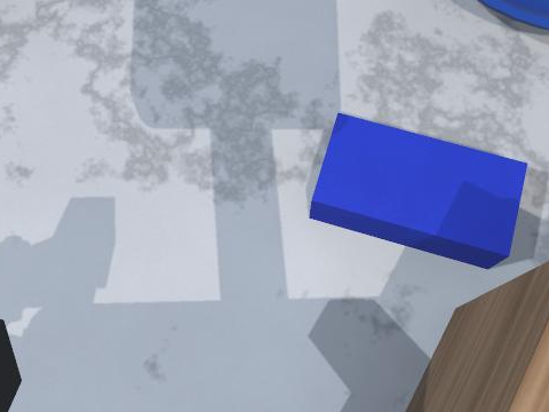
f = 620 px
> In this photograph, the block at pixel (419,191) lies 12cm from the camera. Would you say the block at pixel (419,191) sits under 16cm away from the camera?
yep
